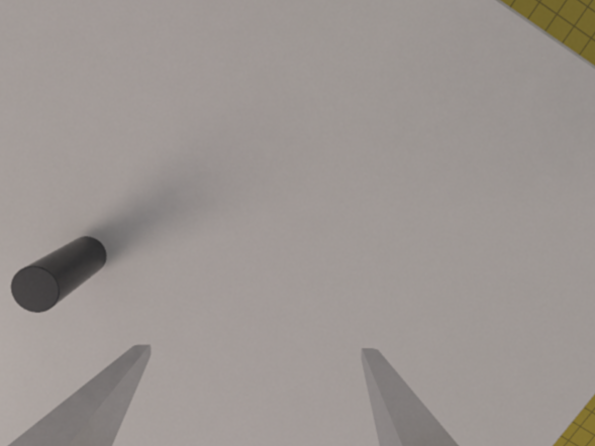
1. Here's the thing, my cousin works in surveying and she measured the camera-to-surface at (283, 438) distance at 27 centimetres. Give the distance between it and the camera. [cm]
27 centimetres
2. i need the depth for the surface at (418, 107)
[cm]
24 centimetres
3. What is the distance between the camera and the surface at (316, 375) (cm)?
26 centimetres
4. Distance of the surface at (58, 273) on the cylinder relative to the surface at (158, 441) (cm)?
12 centimetres
